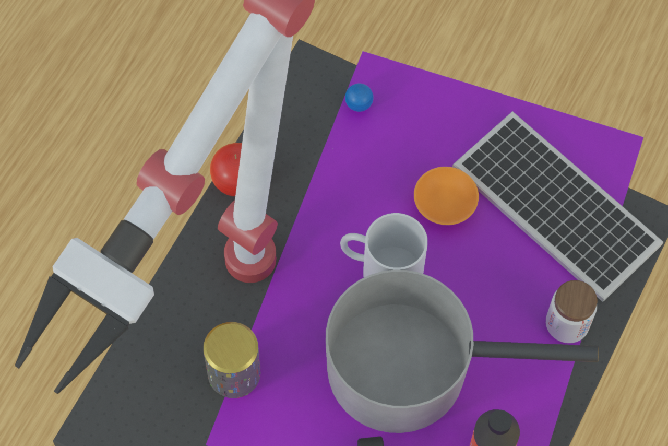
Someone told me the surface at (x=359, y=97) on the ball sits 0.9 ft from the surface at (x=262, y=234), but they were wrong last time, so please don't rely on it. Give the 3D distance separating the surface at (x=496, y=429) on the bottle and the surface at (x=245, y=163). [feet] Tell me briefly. roughly 1.6 ft
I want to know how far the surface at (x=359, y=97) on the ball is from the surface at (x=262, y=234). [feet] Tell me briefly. About 1 ft apart.
